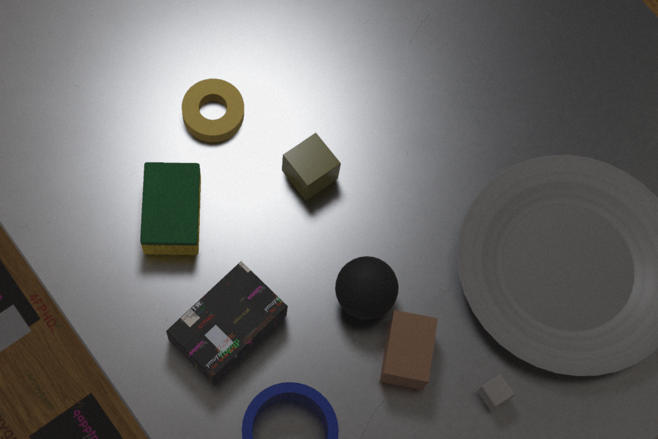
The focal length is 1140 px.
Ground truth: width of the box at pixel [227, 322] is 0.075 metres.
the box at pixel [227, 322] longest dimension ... 0.113 metres
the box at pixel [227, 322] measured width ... 0.075 metres
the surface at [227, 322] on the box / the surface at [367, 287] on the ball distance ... 0.149 metres
